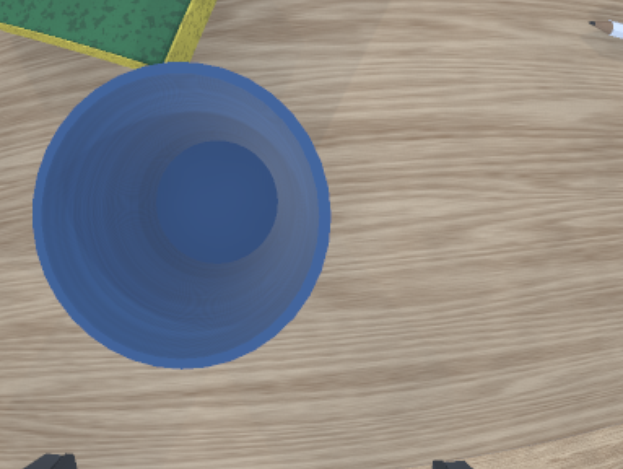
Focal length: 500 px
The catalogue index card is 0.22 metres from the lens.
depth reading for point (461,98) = 0.206 metres
